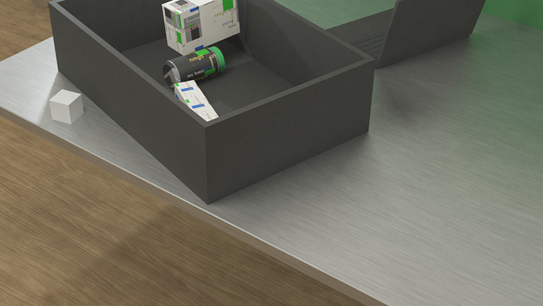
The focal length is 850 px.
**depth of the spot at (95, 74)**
About 1.75 m

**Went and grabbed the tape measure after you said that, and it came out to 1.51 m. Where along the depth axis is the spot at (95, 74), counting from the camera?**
1.51 m

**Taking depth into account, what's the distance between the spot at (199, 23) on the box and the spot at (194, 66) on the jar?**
About 0.08 m

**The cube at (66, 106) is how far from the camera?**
About 1.49 m

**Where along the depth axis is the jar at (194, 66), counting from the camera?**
About 1.59 m

